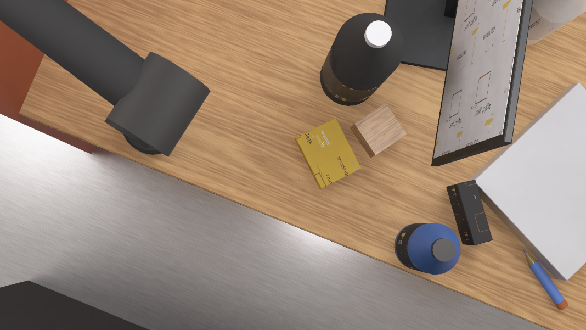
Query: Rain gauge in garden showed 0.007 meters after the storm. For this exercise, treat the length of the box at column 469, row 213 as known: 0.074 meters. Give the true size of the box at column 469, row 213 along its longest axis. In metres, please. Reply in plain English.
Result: 0.074 metres.
